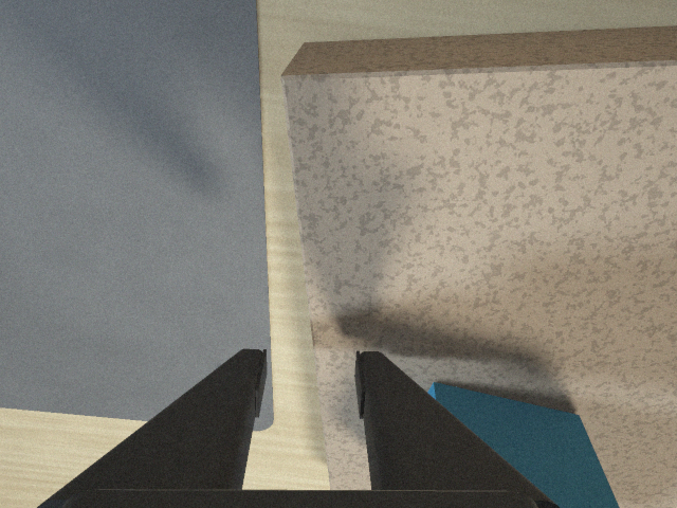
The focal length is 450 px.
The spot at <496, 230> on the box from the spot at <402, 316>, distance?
3.5 cm
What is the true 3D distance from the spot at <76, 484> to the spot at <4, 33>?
12 cm
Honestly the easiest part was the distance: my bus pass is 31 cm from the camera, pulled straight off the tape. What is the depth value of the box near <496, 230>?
10.4 cm
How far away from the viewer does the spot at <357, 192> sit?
10.1 cm
